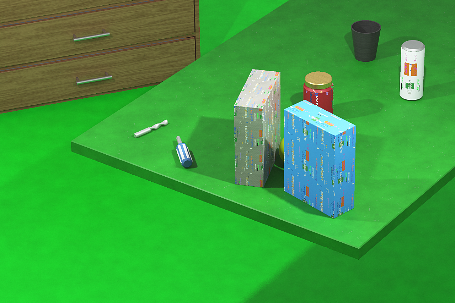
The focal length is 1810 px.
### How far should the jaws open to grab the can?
About 0.05 meters

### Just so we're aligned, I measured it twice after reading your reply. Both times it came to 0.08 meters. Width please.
0.08 meters

